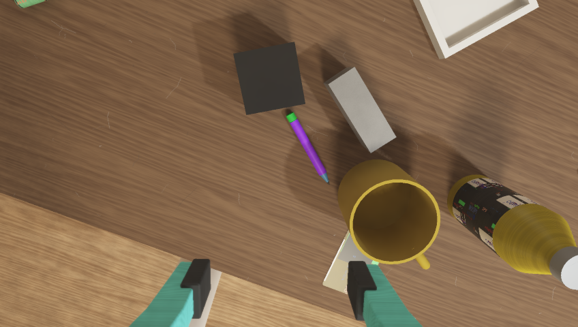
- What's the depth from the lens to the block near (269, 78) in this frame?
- The camera is separated from the block near (269, 78) by 14 in.
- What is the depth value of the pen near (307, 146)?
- The depth at the pen near (307, 146) is 16.5 in.
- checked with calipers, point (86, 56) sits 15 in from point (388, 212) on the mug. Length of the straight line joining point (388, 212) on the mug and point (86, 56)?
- Measured point to point, point (388, 212) on the mug and point (86, 56) are 15 in apart.
